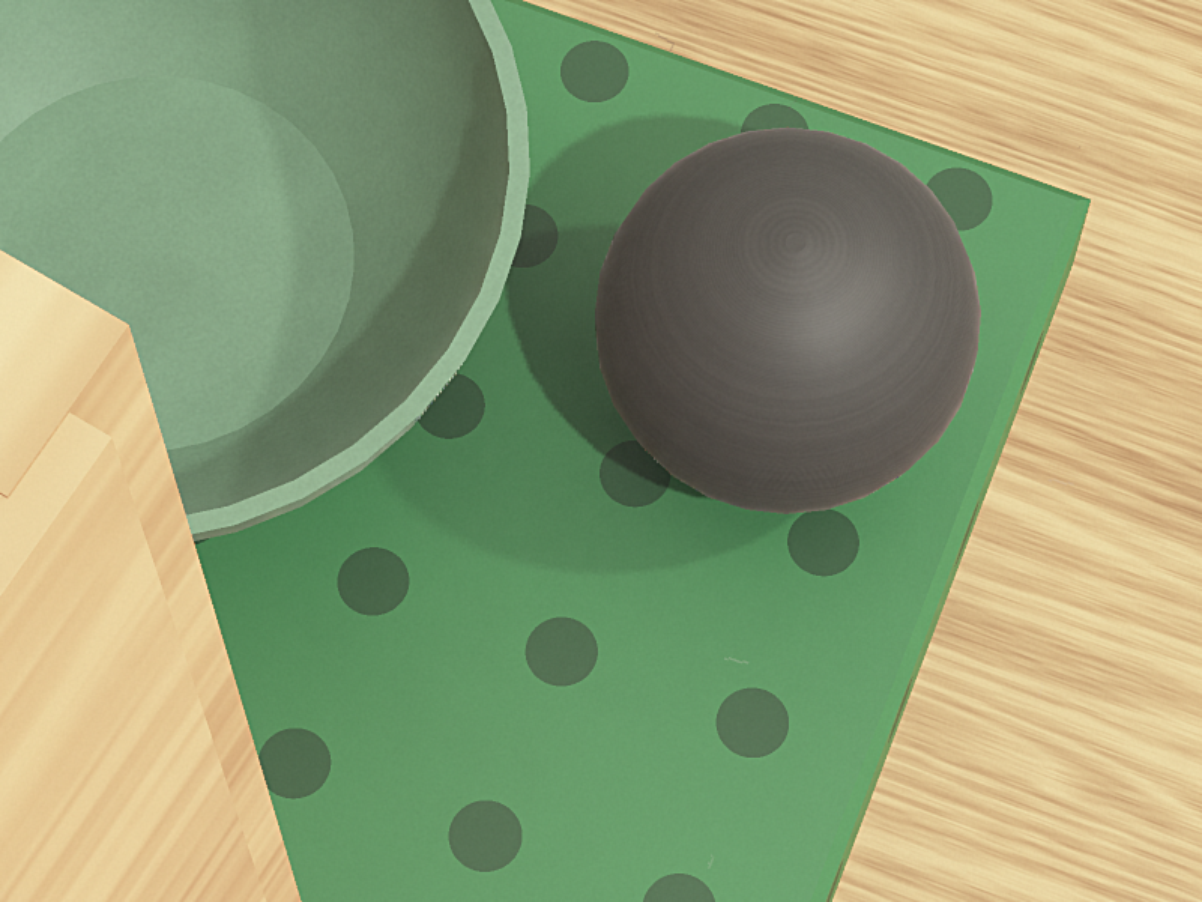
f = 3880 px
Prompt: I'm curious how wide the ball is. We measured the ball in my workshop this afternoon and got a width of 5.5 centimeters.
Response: 5.5 centimeters.

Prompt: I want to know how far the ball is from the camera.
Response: Approximately 54.1 centimeters.

